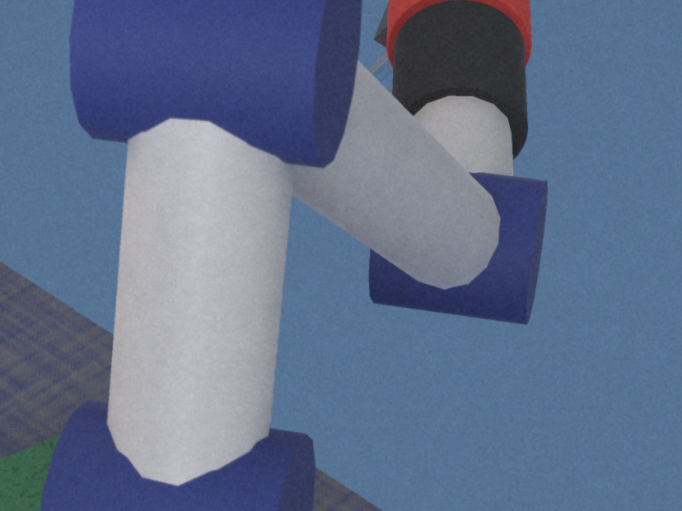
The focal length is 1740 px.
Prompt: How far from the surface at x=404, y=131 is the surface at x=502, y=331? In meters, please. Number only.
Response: 1.689

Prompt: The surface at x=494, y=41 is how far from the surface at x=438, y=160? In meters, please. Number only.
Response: 0.195

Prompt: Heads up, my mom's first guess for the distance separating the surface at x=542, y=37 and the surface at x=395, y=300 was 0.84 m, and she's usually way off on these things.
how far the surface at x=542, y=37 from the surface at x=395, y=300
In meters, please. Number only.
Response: 2.158

